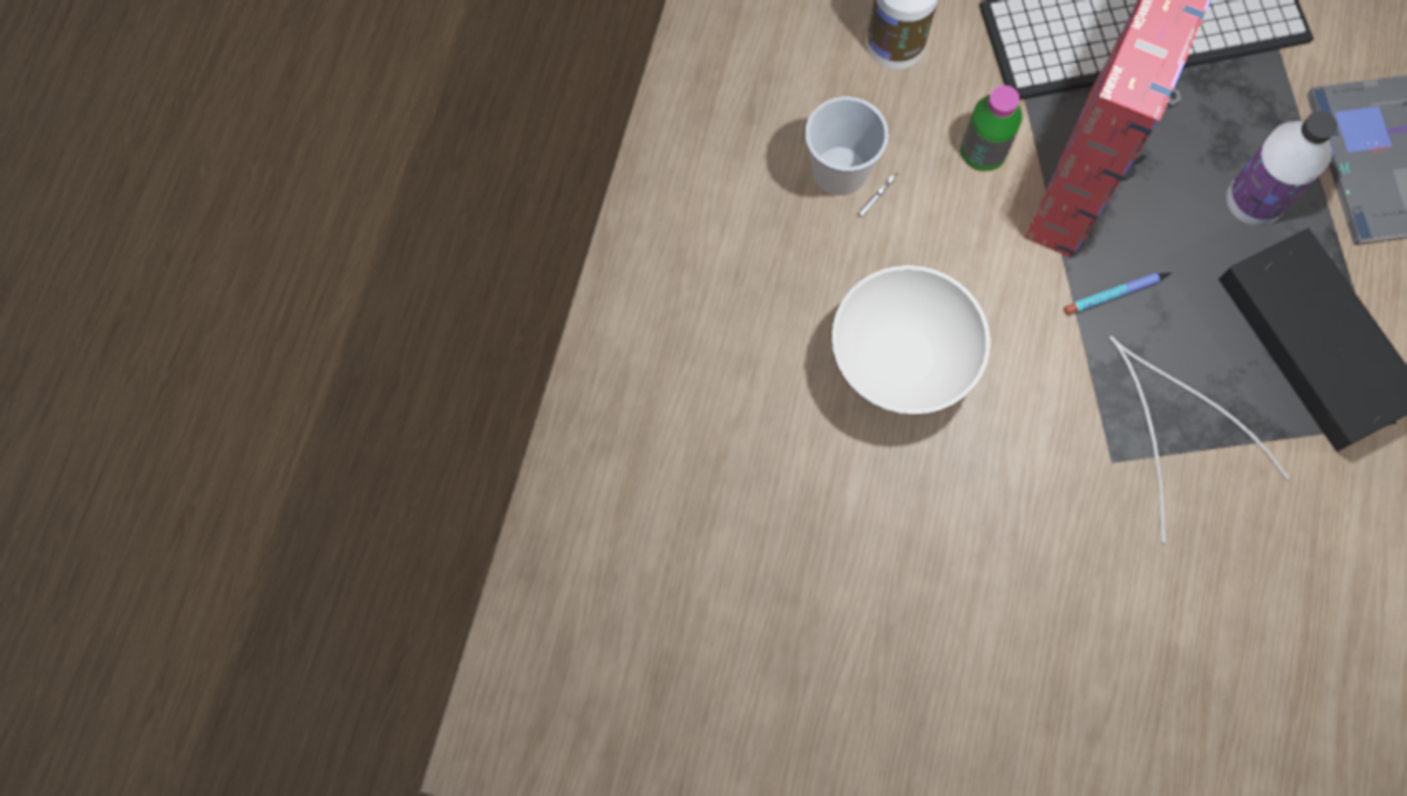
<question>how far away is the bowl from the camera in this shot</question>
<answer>137.8 cm</answer>
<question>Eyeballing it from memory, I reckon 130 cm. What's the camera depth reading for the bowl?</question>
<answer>137.8 cm</answer>
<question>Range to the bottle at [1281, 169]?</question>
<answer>130.9 cm</answer>
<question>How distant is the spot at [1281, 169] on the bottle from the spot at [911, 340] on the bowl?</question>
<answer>40.8 cm</answer>
